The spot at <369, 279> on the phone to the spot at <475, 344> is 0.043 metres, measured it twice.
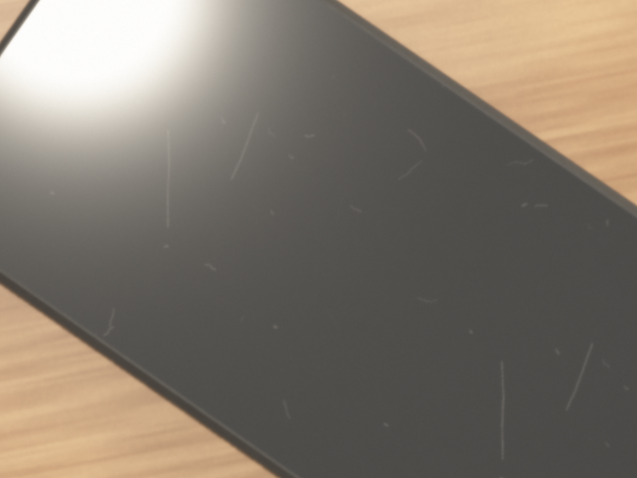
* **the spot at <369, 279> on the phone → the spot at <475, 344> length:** 0.043 metres
